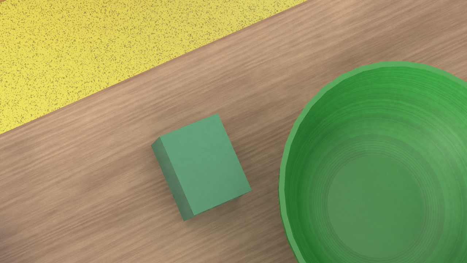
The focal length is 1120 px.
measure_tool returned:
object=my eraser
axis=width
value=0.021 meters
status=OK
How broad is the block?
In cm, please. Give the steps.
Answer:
Depth ≈ 61.8 cm
Opposite edges: (166, 181), (234, 151)
Size in the image = √((234 − 166)² + (181 − 151)²) = 74 px
Actual size = depth × size in the image ÷ focal length = 61.8 × 74 ÷ 1120 = 4.1 cm
